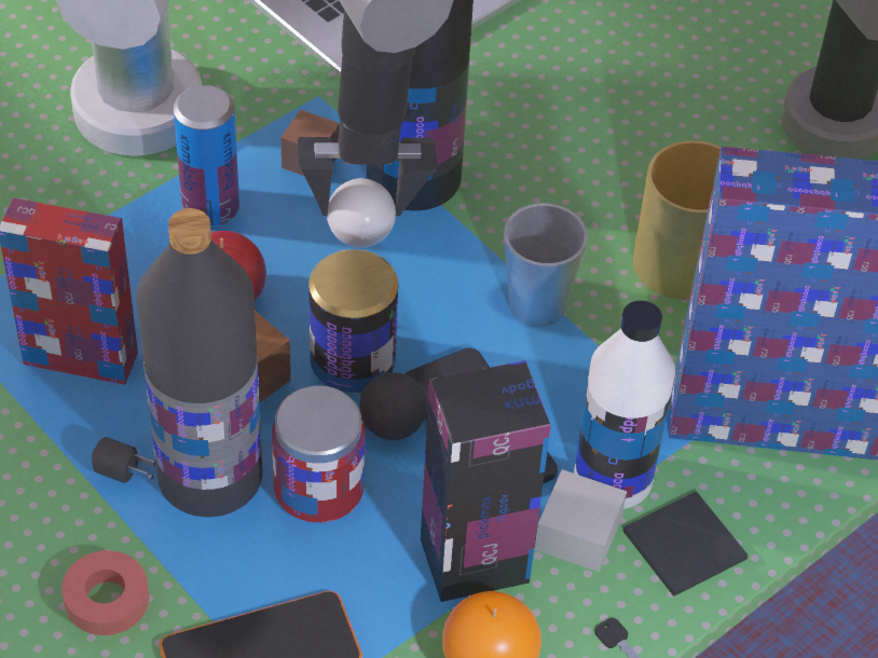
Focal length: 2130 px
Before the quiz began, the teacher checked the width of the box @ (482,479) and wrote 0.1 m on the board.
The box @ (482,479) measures 0.1 m across.
